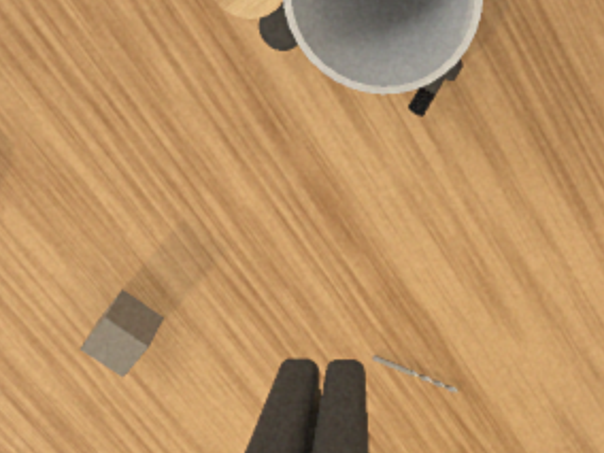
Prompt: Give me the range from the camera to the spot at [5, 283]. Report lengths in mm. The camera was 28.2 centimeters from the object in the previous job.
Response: 600 mm or so.

